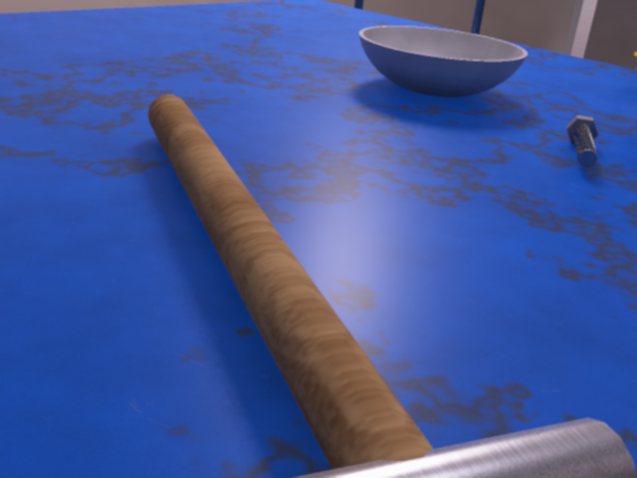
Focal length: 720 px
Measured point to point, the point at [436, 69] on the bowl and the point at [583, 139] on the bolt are 137 millimetres apart.
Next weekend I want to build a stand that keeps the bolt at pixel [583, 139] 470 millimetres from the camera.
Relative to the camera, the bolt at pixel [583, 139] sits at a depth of 471 millimetres.
